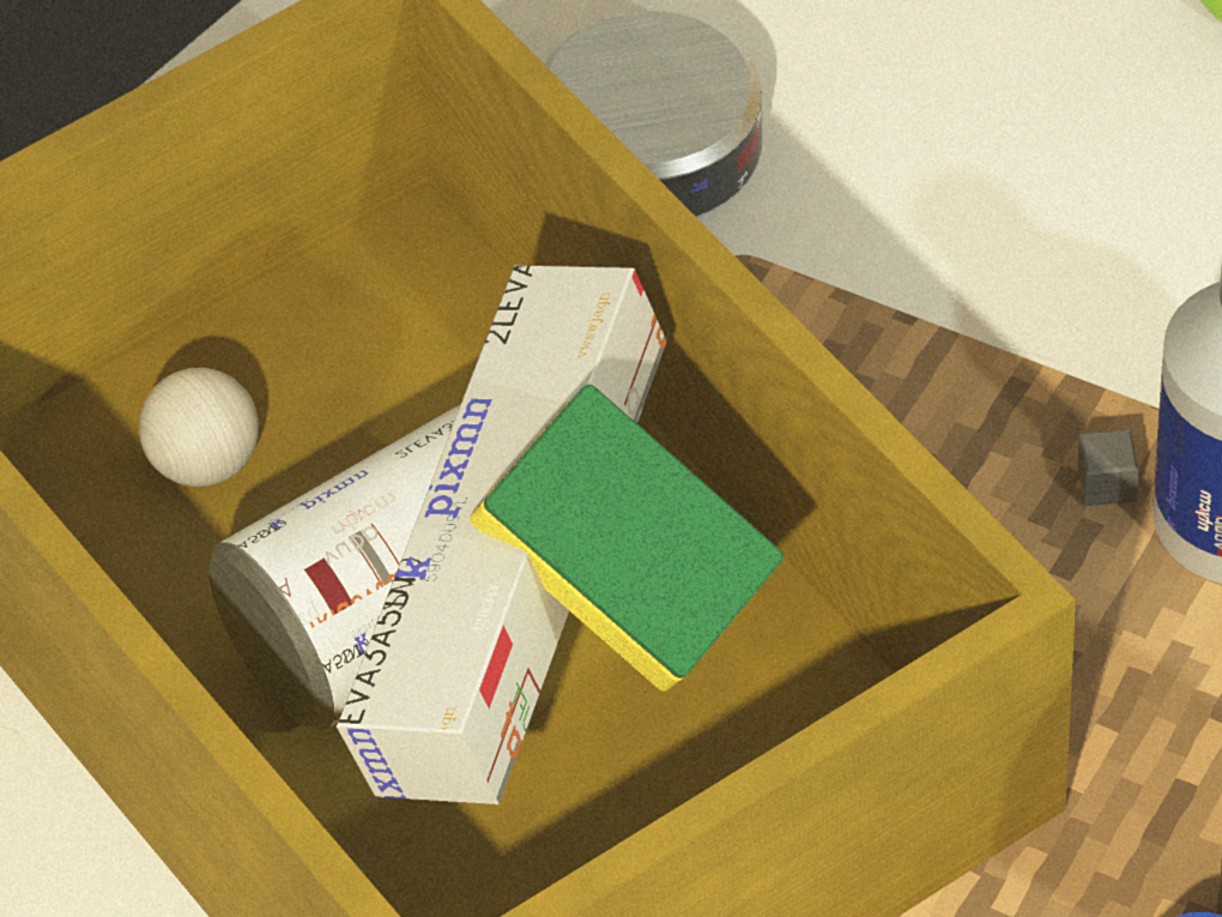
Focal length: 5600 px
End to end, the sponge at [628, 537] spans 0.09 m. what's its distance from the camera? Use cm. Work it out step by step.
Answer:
True size: about 9.0 cm (given)
Edge pixels: (527, 450), (728, 626)
Apparent size = sqrt((728 - 527)^2 + (626 - 450)^2) = 267 px
Depth = focal length * true size / apparent size = 5600 * 9.0 / 267 = 188.8 cm
